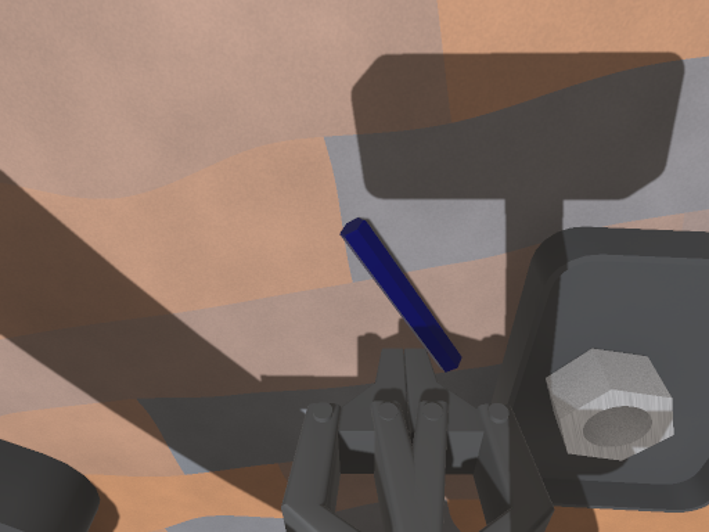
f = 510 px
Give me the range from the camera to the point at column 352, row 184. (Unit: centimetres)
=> 13.5 centimeters.
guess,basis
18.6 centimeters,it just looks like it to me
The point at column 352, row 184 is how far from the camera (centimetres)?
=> 13.5 centimeters.
